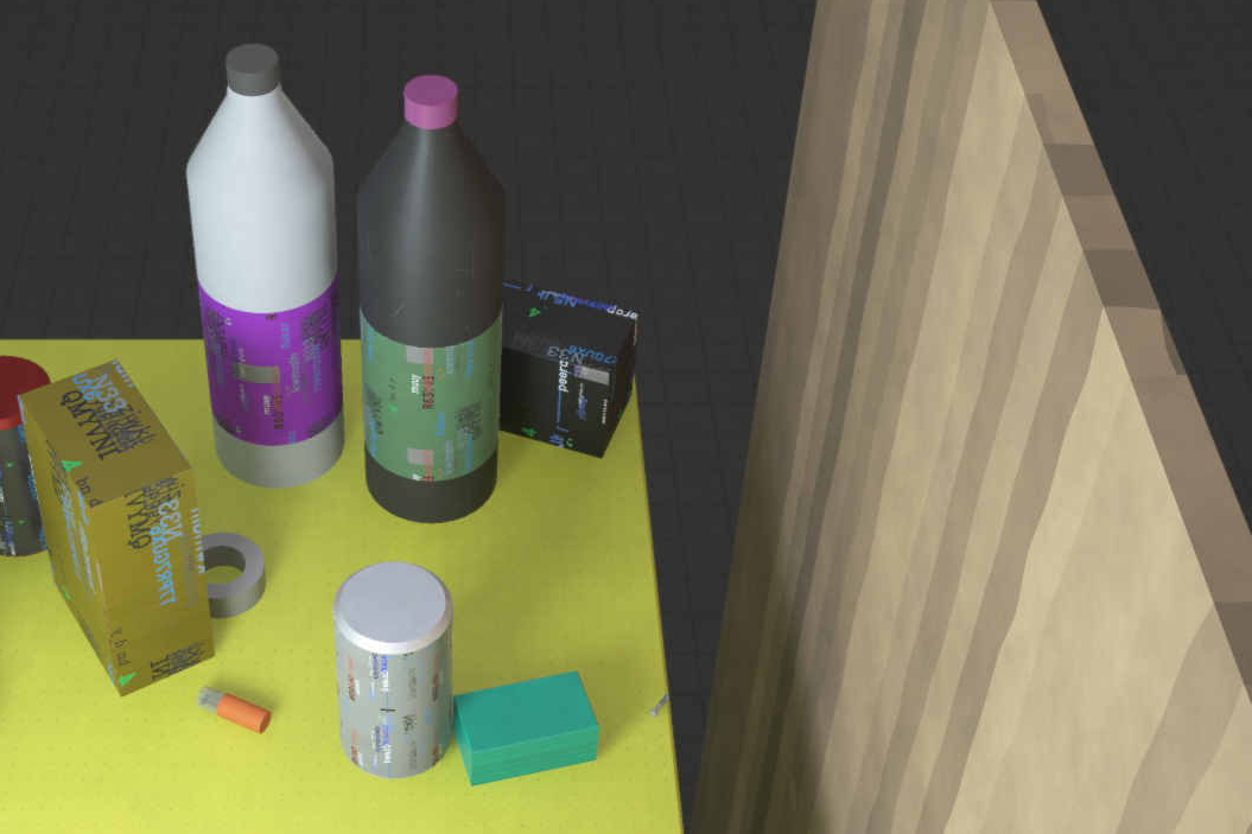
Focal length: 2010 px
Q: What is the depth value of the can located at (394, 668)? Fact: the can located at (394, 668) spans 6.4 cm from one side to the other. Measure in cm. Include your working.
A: Actual span ≈ 6.4 cm (your figure)
Opposite edges: (336, 670), (451, 670)
Apparent span = 451 - 336 = 115 px
Depth = focal length · actual span / apparent span = 2010 · 6.4 / 115 = 111.9 cm
